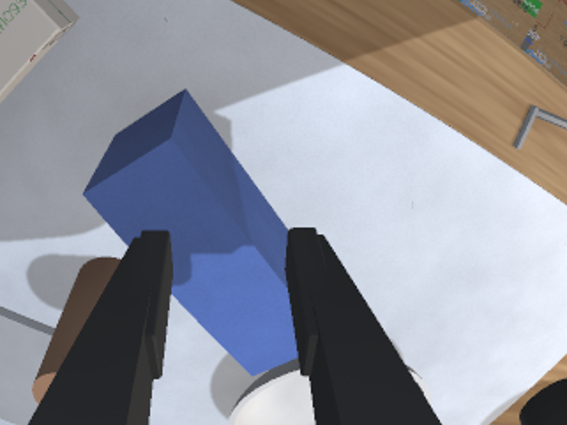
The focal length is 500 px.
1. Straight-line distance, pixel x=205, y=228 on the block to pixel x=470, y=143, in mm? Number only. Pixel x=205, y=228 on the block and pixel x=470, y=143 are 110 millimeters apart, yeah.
110
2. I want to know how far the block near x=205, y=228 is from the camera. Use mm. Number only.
141
